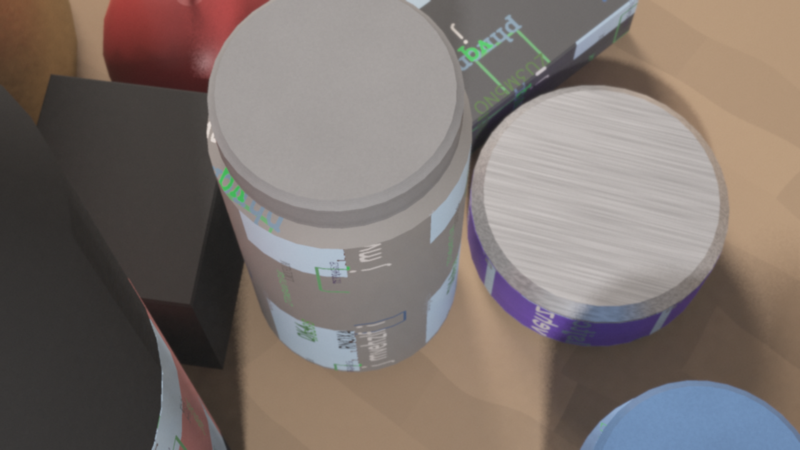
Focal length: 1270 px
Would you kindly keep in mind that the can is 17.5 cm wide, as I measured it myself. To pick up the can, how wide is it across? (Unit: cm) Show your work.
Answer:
True span: about 17.5 cm (as stated)
Answer: 17.5 cm
